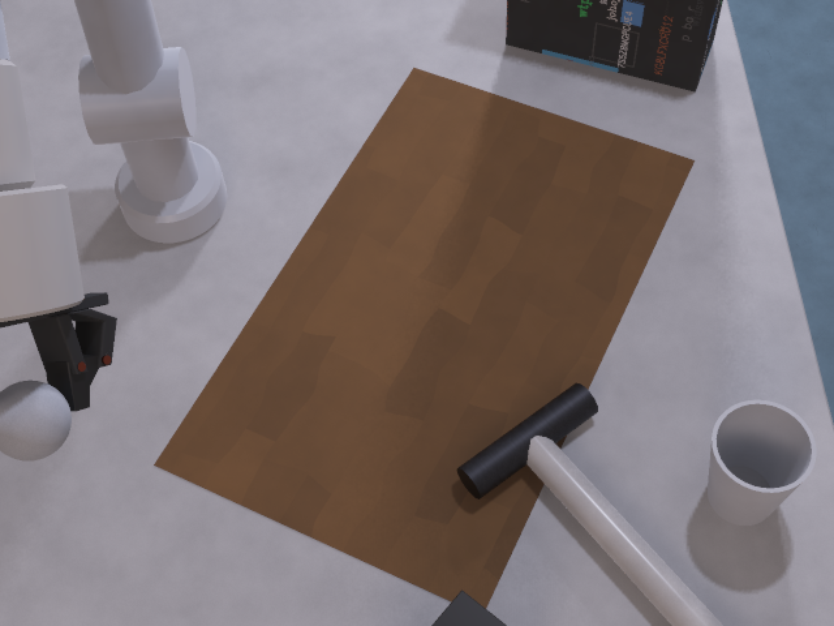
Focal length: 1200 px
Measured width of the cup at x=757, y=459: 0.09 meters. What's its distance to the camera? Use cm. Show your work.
True size ~ 9.0 cm, as given
Edge pixels: (709, 501), (795, 414)
Size in the image = sqrt((795 - 709)**2 + (501 - 414)**2) = 122 px
Depth = focal length * true size / size in the image = 1200 * 9.0 / 122 = 88.5 cm
